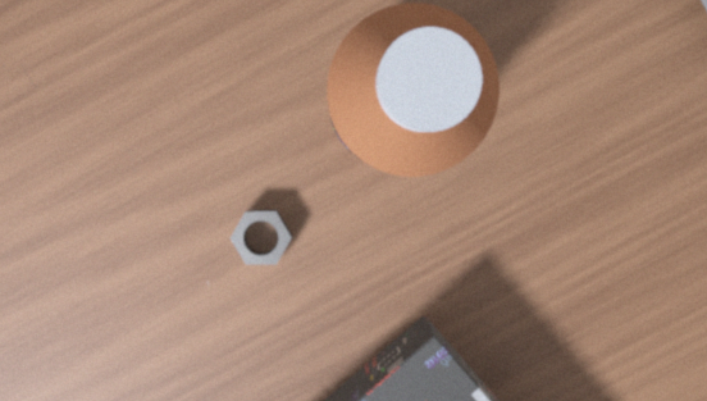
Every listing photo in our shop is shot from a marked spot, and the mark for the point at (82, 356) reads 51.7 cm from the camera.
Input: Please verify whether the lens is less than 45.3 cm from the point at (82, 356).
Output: No
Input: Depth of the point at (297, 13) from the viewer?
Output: 50.4 cm from the camera.
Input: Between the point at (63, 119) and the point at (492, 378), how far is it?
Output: Straight line: 32.1 cm.
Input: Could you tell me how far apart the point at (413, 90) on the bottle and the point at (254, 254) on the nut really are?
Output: It comes to 22.7 cm.
